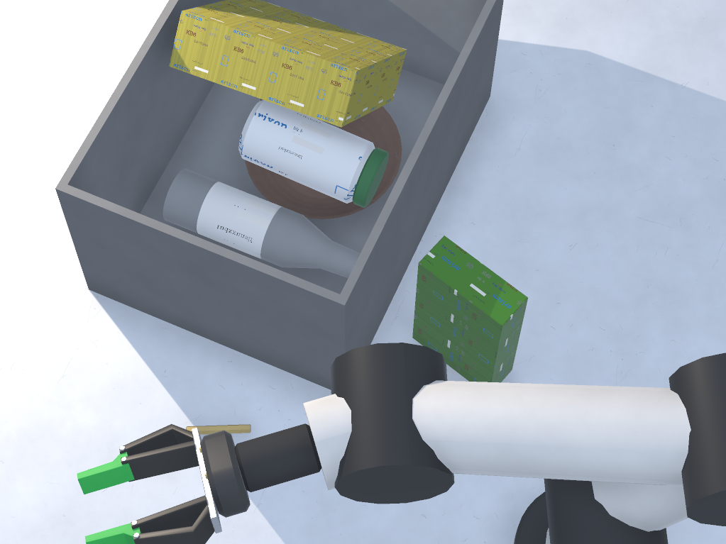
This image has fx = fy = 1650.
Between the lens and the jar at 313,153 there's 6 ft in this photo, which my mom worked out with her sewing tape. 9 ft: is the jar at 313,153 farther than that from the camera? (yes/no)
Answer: no
